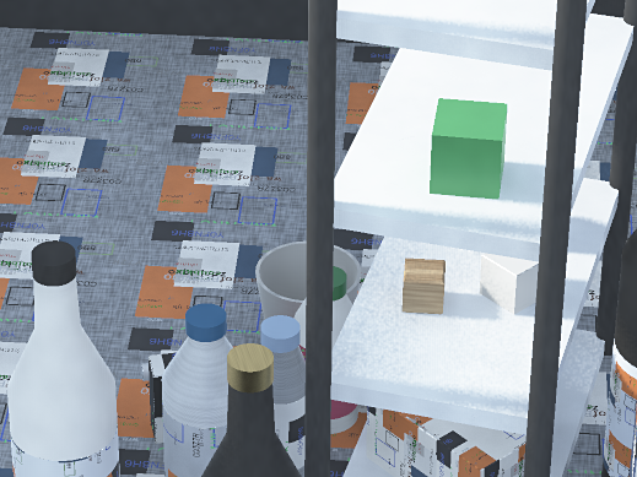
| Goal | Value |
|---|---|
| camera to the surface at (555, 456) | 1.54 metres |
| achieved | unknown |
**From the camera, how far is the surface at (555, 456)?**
approx. 2.04 metres

